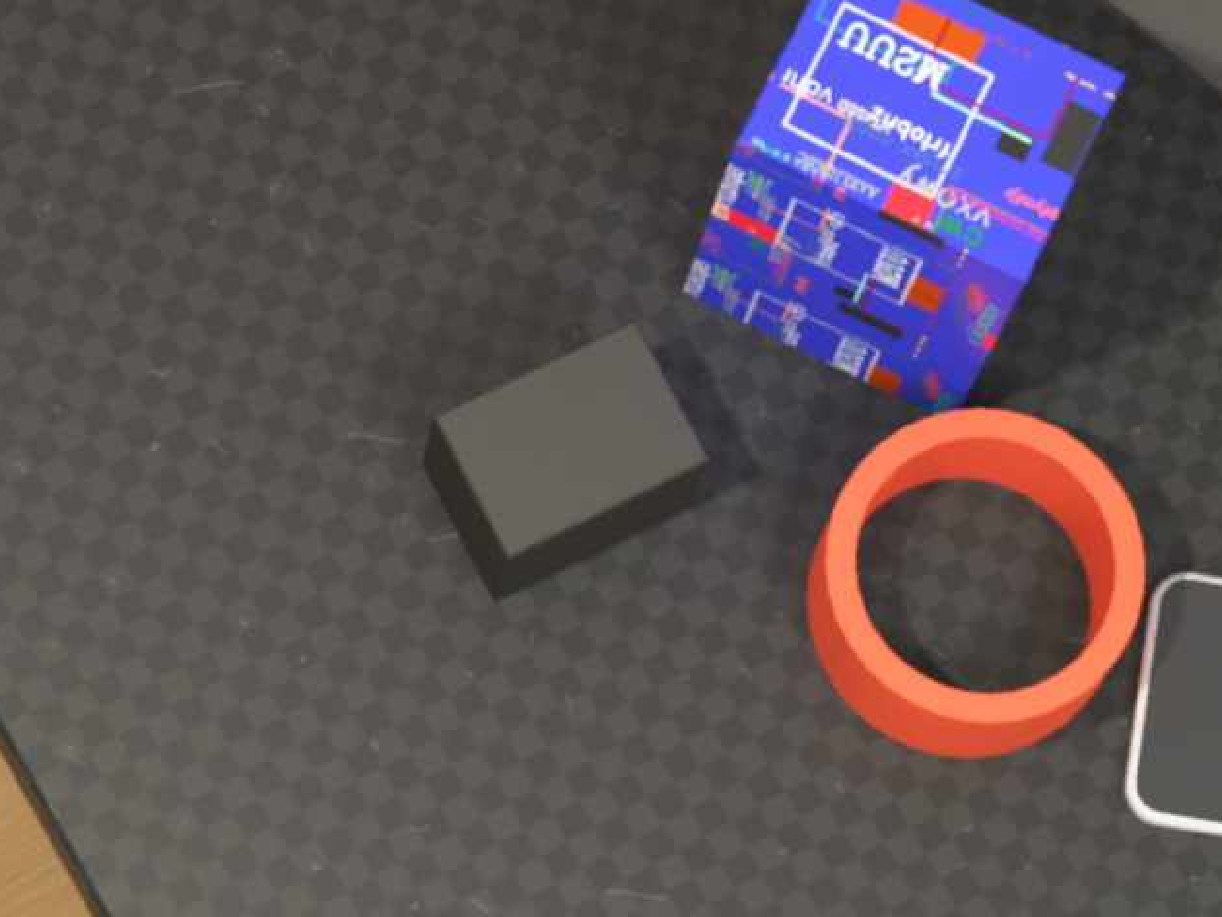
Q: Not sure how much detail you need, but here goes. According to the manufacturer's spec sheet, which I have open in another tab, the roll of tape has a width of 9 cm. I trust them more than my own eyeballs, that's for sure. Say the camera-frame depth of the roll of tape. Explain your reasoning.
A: Actual size = 9.0 cm (as stated)
Edge pixels: (842, 494), (1105, 670)
Size in pixels = sqrt((1105 - 842)^2 + (670 - 494)^2) = 316 px
Focal length ≈ 7390 px
Depth = focal length * actual size / size in pixels = 7390 * 9.0 / 316 = 210.5 cm
